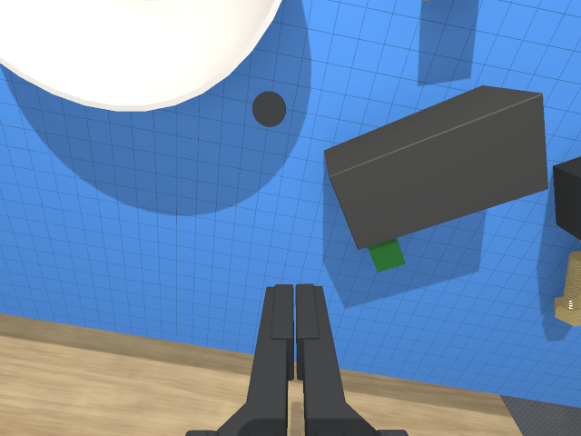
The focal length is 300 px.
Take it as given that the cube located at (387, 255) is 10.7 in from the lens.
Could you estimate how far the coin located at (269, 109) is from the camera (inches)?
9.5 in
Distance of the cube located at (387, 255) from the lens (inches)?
10.7 in
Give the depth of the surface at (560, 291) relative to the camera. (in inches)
12.3 in
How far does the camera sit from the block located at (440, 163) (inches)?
7.5 in
